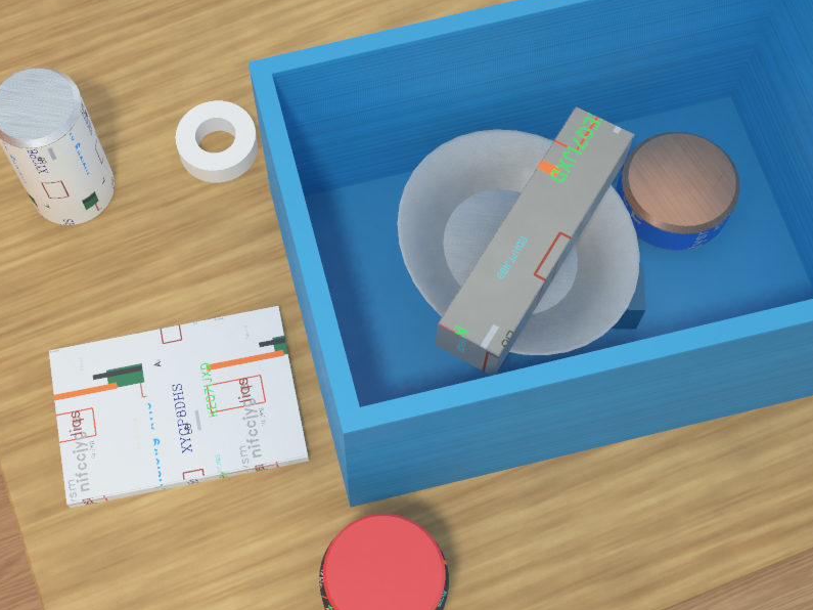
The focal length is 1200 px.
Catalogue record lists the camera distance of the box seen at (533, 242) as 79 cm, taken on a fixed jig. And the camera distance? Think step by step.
Depth = 79.0 cm (as stated)
There's nothing to calculate: the depth is 79.0 cm.
